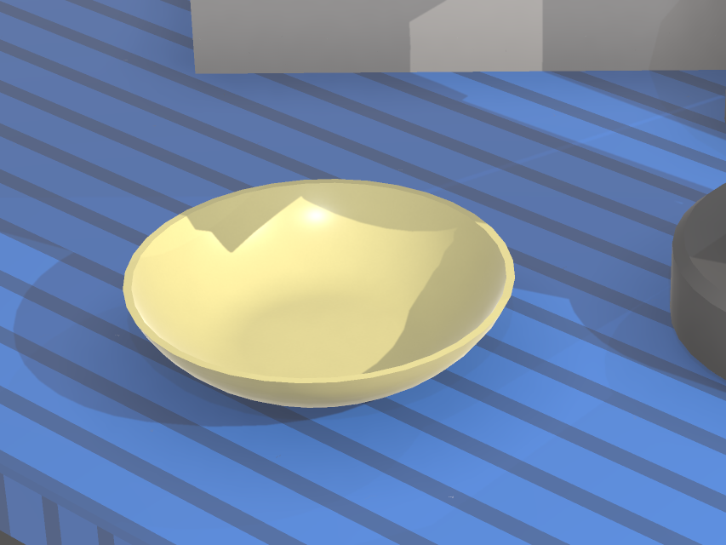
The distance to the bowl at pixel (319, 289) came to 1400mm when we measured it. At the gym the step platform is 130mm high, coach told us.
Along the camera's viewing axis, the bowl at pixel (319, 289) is 1400mm out.
